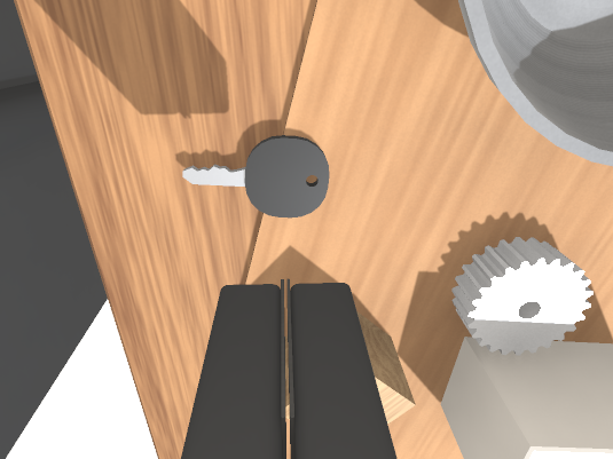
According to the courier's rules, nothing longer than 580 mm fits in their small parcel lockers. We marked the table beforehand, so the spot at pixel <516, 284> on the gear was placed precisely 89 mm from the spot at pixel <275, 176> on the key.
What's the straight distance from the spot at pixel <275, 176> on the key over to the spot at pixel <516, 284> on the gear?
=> 89 mm.
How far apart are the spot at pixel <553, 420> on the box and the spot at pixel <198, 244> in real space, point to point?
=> Around 133 mm.
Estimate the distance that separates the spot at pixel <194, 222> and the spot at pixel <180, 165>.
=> Around 21 mm.
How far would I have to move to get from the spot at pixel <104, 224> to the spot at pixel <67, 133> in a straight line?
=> Around 33 mm.
